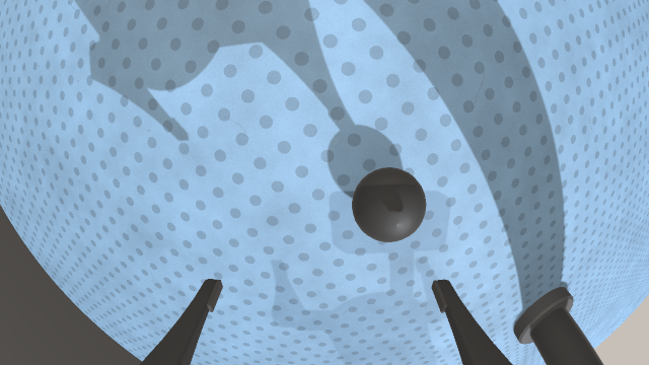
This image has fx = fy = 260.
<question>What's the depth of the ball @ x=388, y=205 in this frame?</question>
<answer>~11.8cm</answer>
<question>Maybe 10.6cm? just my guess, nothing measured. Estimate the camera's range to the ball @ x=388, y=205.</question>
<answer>~11.8cm</answer>
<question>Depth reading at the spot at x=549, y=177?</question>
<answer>~15.4cm</answer>
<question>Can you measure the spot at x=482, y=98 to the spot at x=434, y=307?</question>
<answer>~17.7cm</answer>
